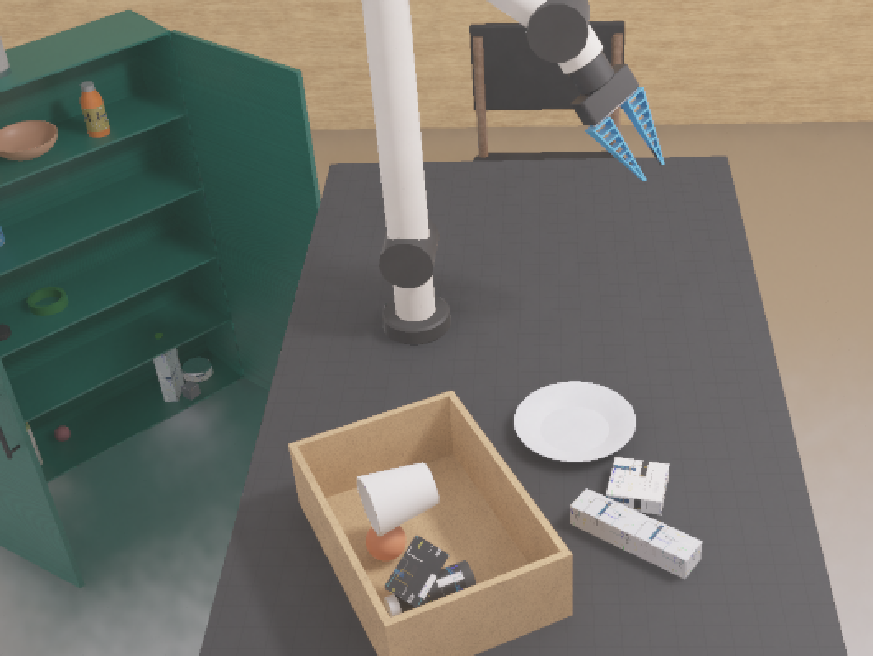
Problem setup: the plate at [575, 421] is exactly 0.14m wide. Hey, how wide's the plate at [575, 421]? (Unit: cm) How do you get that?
True size ≈ 14.0 cm (given)
No estimate is needed, so the answer is 14.0 cm.
